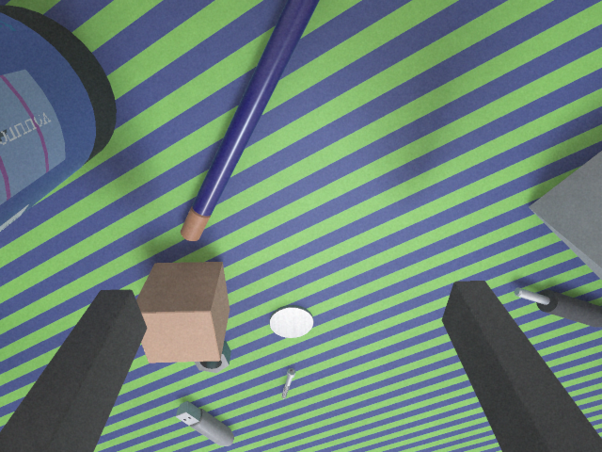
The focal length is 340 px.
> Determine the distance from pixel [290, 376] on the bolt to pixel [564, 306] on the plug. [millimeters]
139 mm
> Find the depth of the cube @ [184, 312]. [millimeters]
125 mm
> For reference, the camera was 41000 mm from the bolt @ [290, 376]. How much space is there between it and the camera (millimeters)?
It looks closer to 188 mm, so I'd double-check that 41000 mm.
